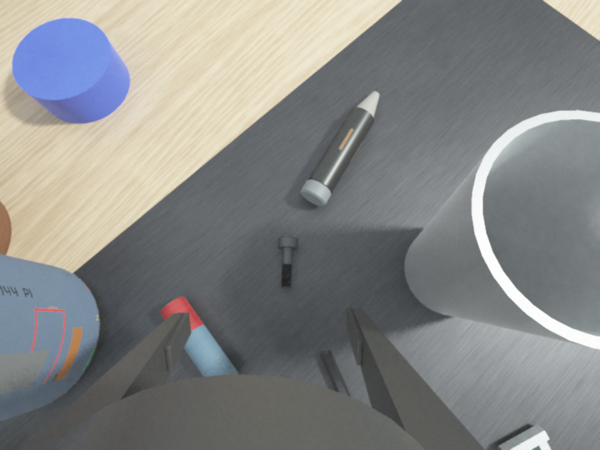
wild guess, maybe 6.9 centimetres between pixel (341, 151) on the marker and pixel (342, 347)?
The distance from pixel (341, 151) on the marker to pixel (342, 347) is 10.9 centimetres.
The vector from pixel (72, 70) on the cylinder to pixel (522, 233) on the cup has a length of 25.9 centimetres.
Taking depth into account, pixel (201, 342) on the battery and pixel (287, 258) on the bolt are 6.1 centimetres apart.
